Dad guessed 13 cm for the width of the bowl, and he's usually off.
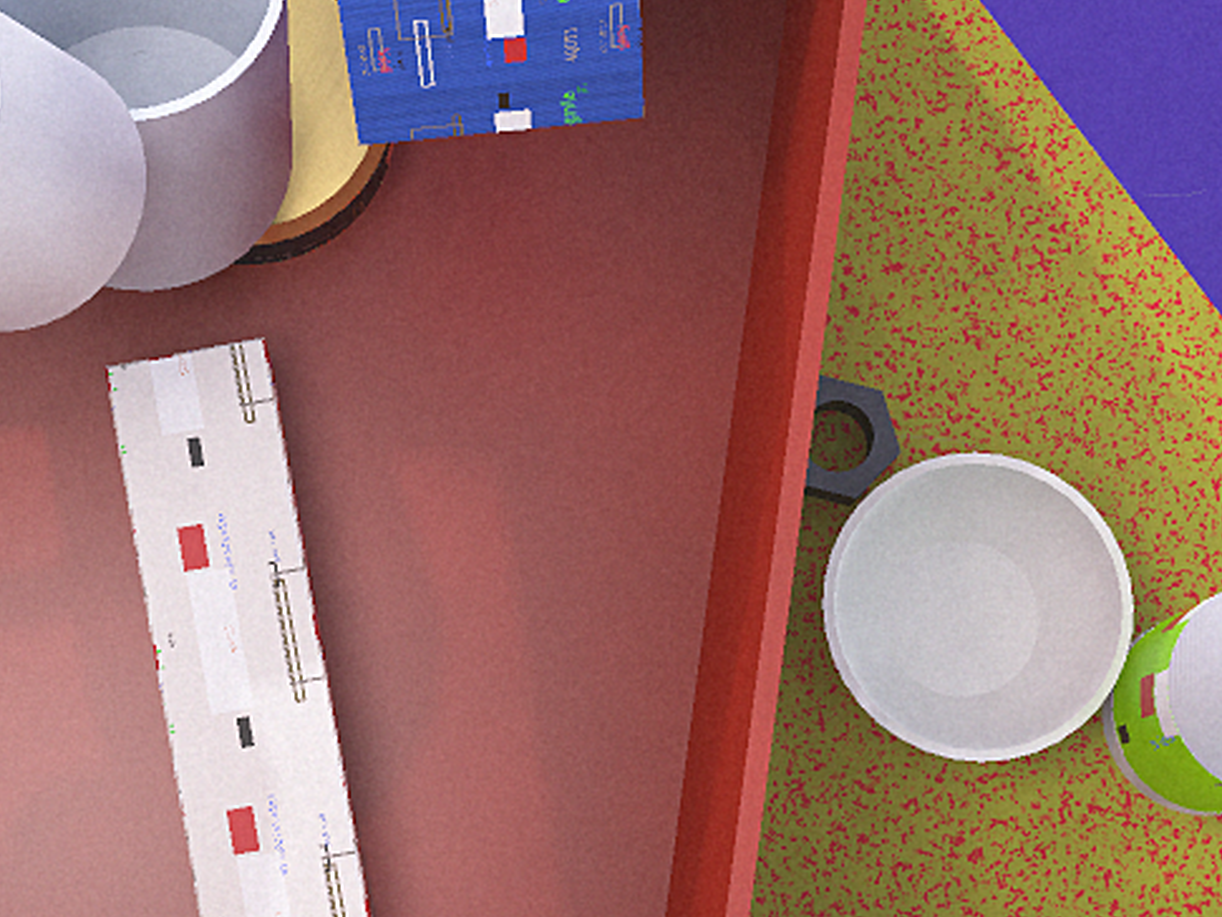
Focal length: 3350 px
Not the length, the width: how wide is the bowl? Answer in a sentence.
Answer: I'd say 8.5 cm.
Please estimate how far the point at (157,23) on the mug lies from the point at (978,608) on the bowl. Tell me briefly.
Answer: approx 28.8 cm
